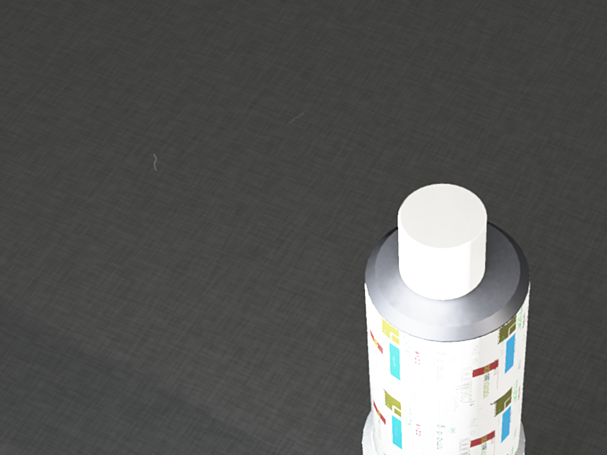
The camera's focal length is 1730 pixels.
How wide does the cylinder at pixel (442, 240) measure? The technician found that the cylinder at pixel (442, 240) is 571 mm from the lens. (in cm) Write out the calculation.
Distance from the camera = 57.1 cm (given)
Edges: (399, 241), (485, 241)
Apparent size = 485 - 399 = 86 px
Real size = distance from the camera · apparent size / focal length = 57.1 · 86 / 1730 = 2.8 cm
